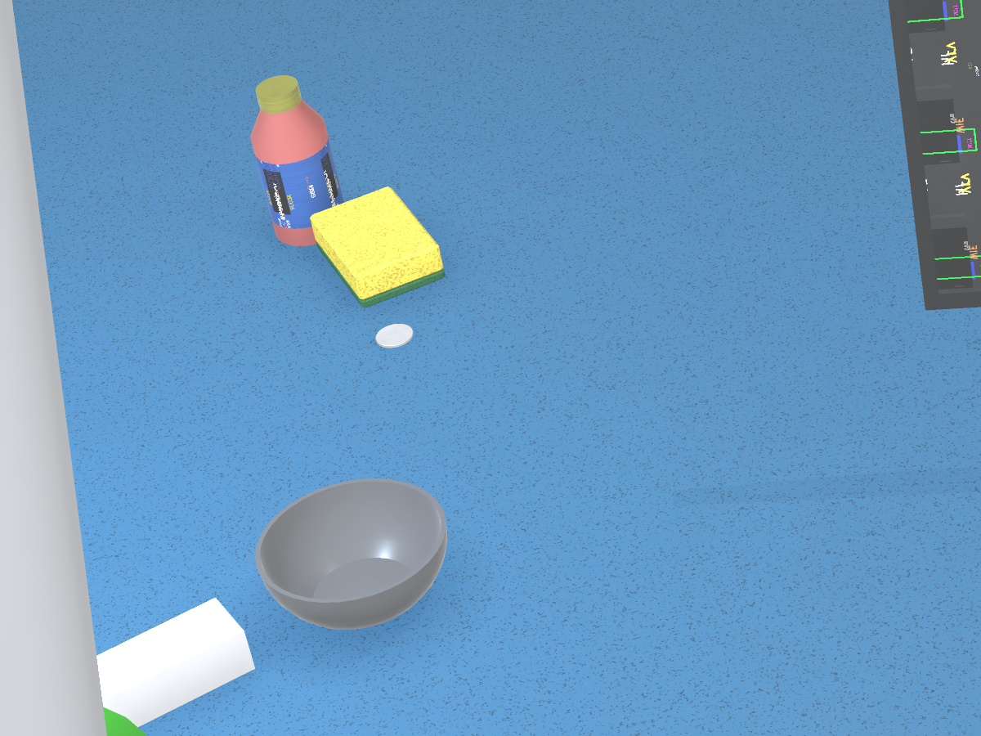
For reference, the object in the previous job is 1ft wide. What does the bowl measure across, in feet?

The true width of the bowl is 0.4ft.

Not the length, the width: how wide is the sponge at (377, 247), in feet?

The width of the sponge at (377, 247) is 0.2ft.

